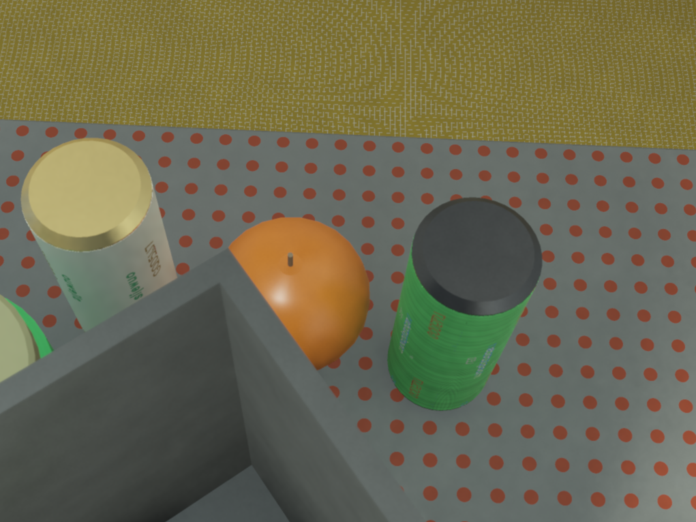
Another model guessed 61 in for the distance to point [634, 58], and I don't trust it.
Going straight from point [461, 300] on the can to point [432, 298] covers 0.5 in.
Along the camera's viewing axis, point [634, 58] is 68.9 in out.
